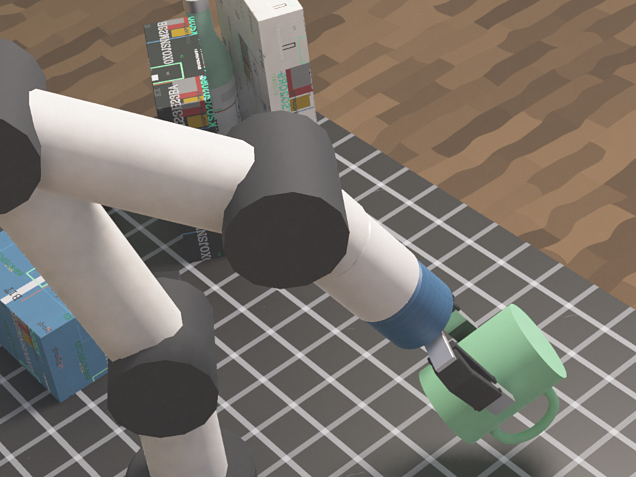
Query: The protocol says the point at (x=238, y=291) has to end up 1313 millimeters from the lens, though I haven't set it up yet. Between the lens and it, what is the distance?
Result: The point at (x=238, y=291) sits about 1639 millimeters away.
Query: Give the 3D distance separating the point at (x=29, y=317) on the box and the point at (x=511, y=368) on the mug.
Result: Straight line: 512 millimeters.
